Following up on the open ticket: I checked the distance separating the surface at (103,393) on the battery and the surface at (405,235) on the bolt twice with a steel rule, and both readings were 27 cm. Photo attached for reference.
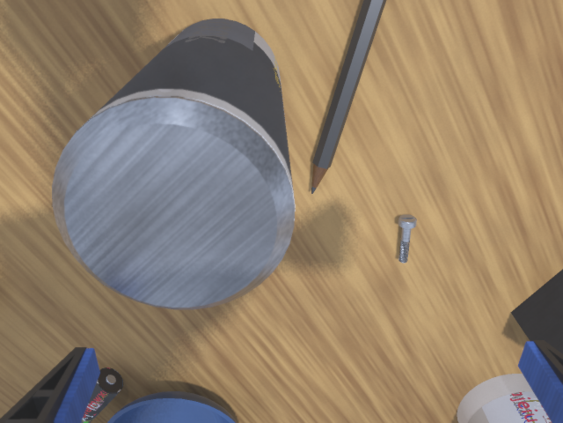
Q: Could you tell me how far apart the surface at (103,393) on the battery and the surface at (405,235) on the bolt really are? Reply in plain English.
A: I'll go with the given 27 cm.
